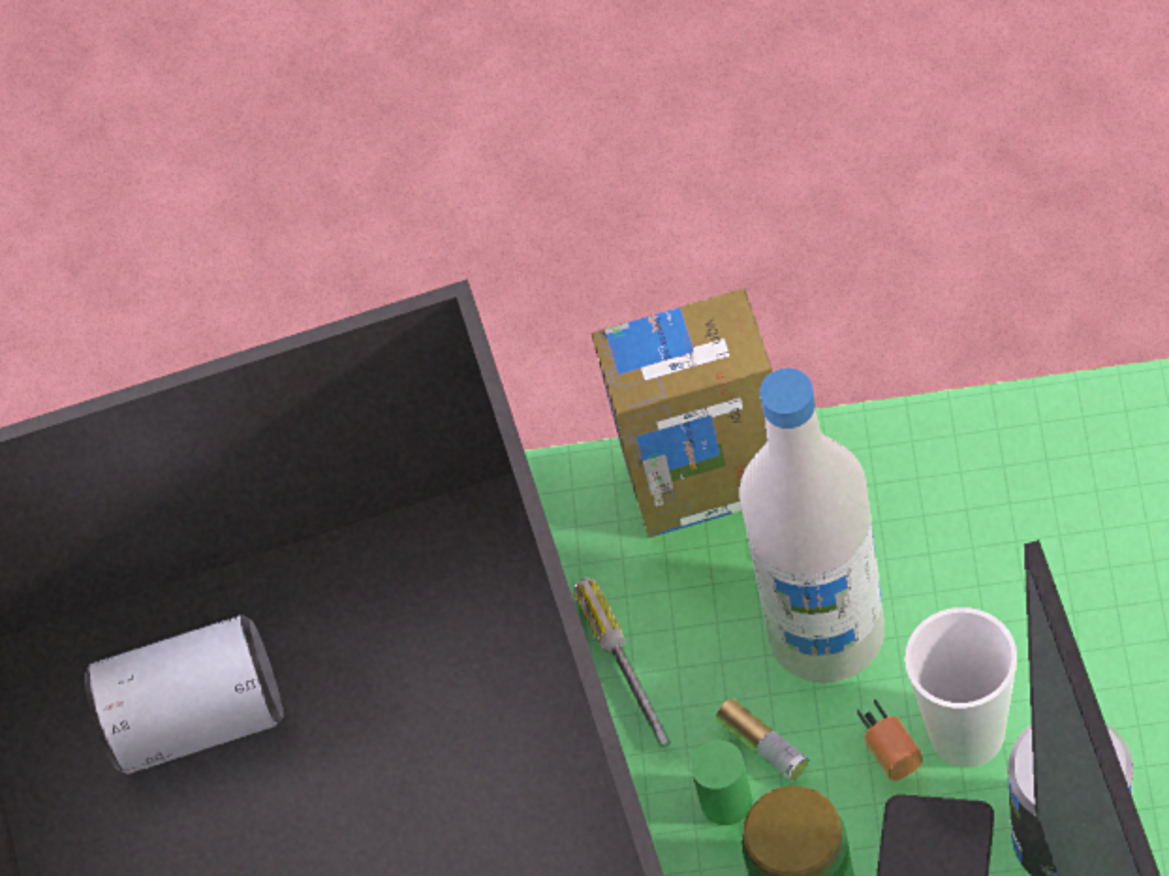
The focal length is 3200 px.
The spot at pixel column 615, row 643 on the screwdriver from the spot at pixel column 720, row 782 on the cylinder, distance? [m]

0.15m

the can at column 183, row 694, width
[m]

0.07m

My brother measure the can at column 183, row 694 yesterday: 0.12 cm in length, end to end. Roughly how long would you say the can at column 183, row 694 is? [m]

I think there's been a mix-up: it looks like 0.12m, not 0.12 cm.

